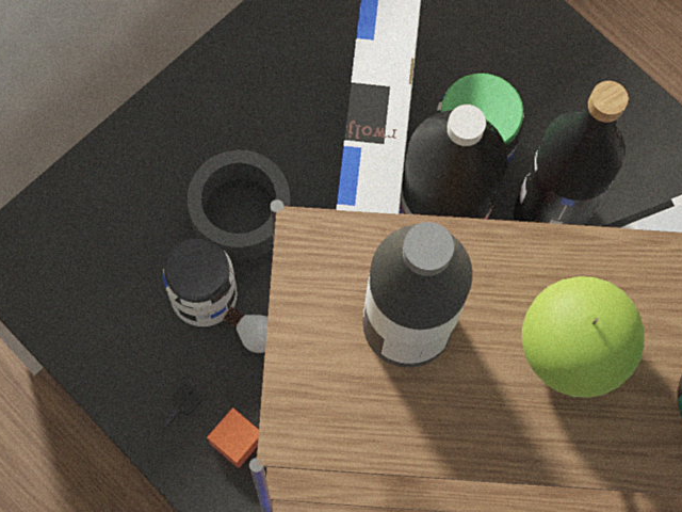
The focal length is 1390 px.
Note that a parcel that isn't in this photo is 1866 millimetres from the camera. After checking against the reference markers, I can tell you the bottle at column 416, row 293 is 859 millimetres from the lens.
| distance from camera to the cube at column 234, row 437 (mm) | 1335 |
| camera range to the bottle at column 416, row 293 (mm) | 859 |
